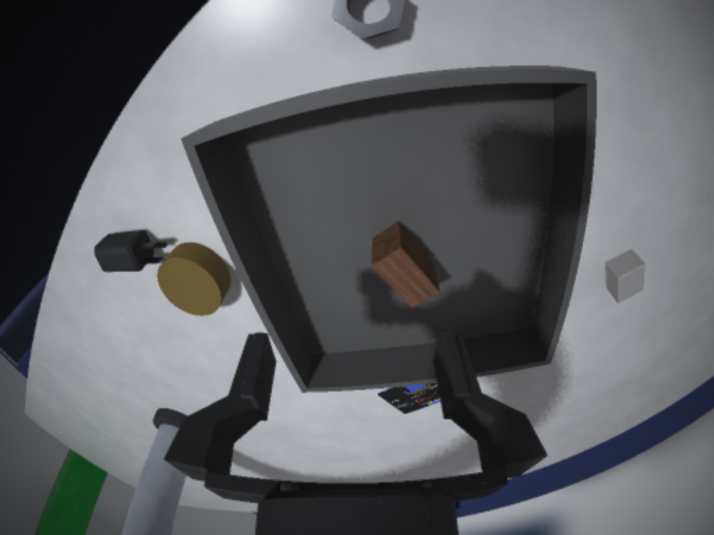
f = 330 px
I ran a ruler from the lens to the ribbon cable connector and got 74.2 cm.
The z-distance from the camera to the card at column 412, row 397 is 31.6 cm.
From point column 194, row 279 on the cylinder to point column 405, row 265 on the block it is 14.5 cm.
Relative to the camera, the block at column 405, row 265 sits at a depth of 18 cm.
